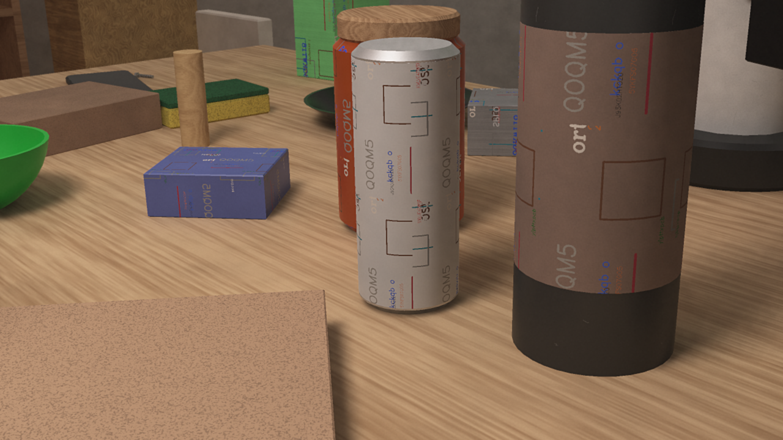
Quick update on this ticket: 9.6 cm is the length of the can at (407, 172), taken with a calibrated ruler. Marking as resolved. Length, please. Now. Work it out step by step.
Physical size ~ 9.6 cm, as given
So the length is 9.6 cm.
